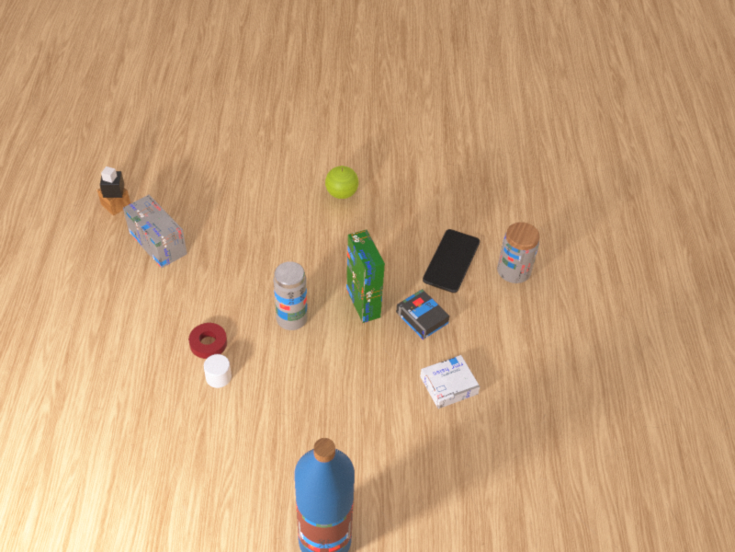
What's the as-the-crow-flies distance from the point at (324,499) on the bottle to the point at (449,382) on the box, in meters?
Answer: 0.45
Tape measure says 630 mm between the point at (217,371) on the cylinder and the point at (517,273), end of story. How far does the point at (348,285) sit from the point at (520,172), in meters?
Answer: 0.53
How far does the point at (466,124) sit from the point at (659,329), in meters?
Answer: 0.69
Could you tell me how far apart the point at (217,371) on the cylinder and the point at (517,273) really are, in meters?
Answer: 0.63
